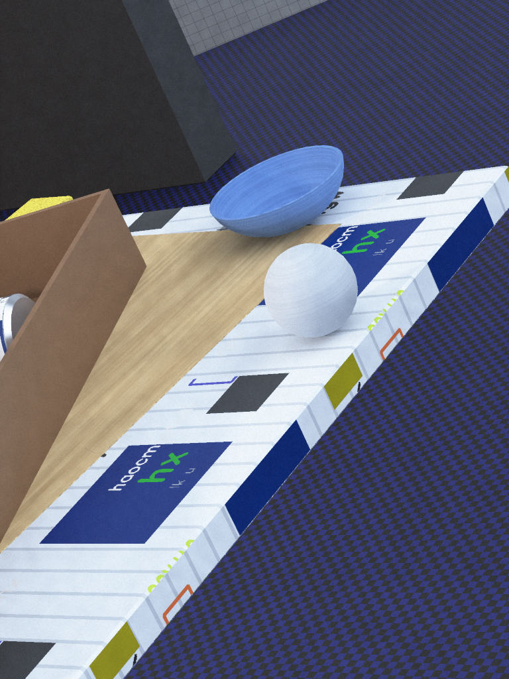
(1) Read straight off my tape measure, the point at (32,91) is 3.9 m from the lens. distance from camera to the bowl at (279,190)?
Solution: 1.81 m.
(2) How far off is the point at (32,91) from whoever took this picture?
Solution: 3.9 m.
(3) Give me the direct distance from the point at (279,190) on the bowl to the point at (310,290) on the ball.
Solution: 0.3 m.
